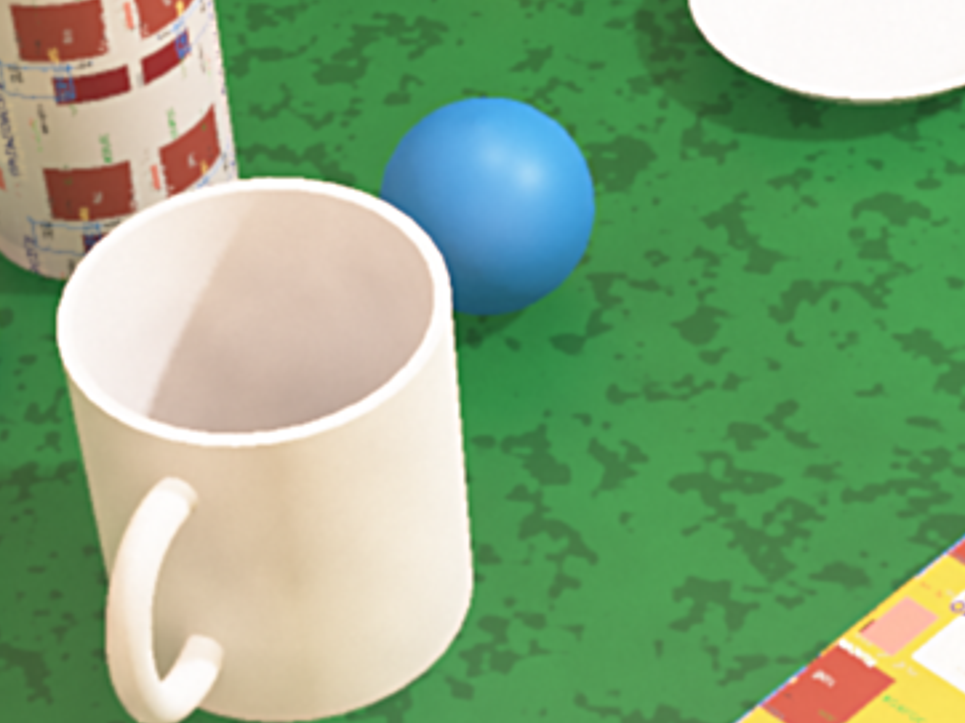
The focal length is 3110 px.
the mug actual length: 130 mm
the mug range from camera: 707 mm
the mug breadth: 88 mm
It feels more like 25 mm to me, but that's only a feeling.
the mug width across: 88 mm
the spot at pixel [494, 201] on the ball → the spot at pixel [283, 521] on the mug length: 143 mm
